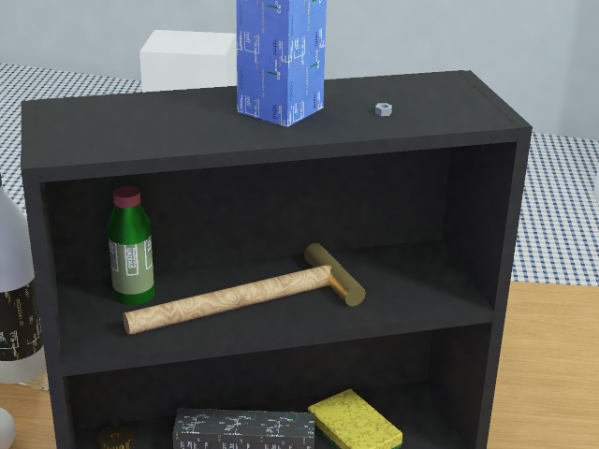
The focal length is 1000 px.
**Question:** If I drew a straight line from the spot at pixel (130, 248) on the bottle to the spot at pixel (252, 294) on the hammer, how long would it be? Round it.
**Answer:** It's about 6 inches.

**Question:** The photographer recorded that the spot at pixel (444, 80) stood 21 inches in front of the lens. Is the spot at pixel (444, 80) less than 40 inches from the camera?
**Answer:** yes

